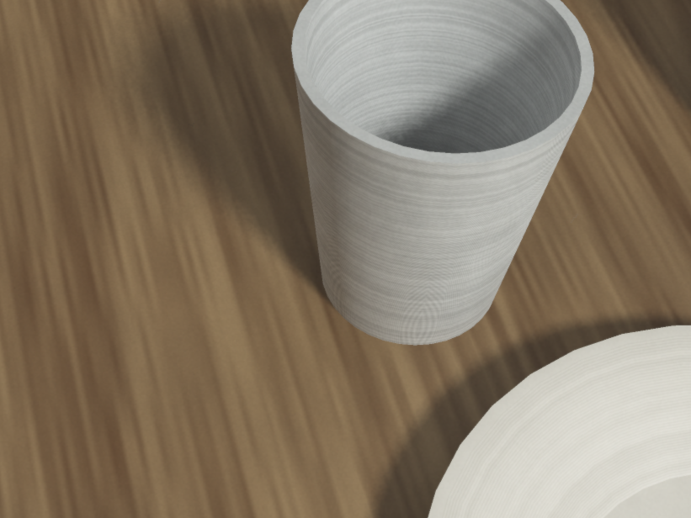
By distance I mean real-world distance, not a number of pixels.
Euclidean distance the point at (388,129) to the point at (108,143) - 0.091 meters
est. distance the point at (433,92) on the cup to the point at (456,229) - 0.06 meters
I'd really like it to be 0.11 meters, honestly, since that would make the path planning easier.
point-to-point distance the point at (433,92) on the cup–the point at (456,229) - 0.06 meters
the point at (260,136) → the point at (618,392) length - 0.137 meters
